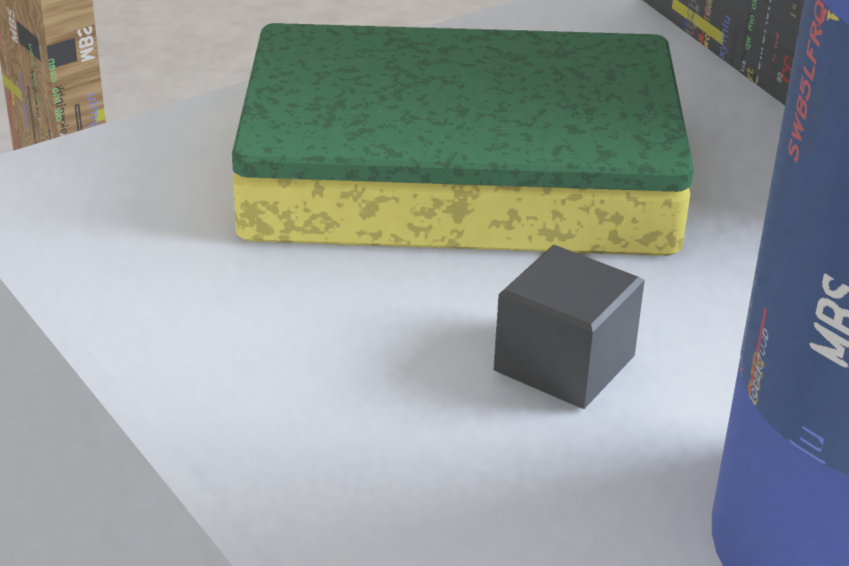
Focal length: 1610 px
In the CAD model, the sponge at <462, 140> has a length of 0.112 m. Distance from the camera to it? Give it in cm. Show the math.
True size = 11.2 cm (given)
Edge pixels: (237, 130), (689, 145)
Size in the image = √((689 - 237)² + (145 - 130)²) = 452 px
Depth = focal length × true size / size in the image = 1610 × 11.2 / 452 = 39.9 cm
